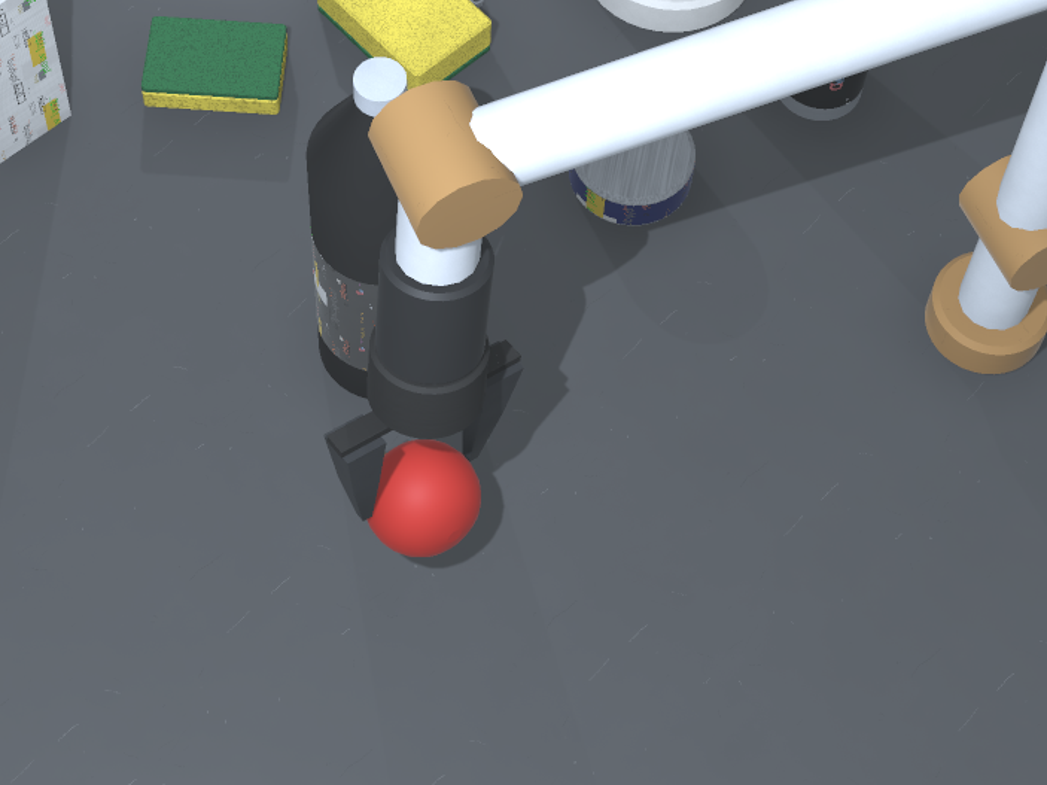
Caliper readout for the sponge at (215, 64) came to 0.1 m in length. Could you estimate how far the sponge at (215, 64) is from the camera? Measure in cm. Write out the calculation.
True size = 10.0 cm (your figure)
Edges: (144, 60), (283, 69)
Size in pixels = sqrt((283 - 144)^2 + (69 - 60)^2) = 139 px
Focal length ≈ 2420 px
Depth = focal length * true size / size in pixels = 2420 * 10.0 / 139 = 174.1 cm
